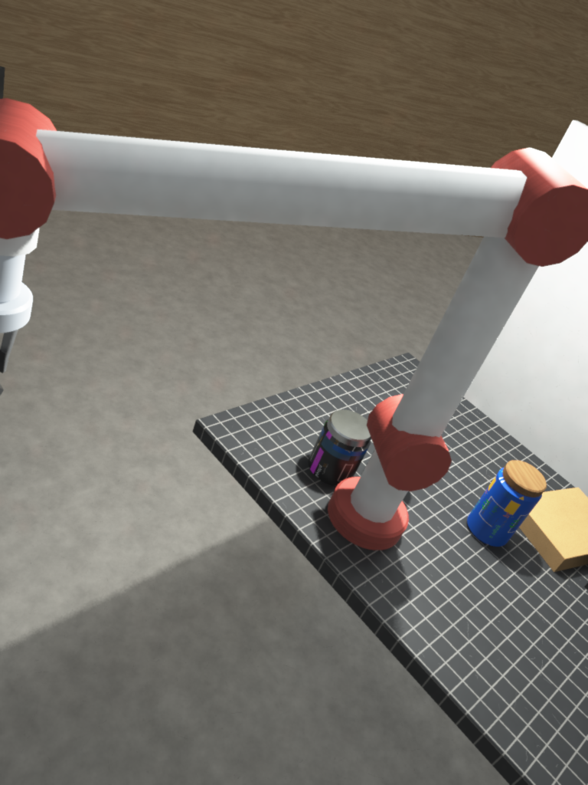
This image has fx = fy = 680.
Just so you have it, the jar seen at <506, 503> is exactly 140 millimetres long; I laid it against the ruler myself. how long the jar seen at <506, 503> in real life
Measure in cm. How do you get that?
Actual span ≈ 14.0 cm (given)
There's nothing to calculate: the length is 14.0 cm.
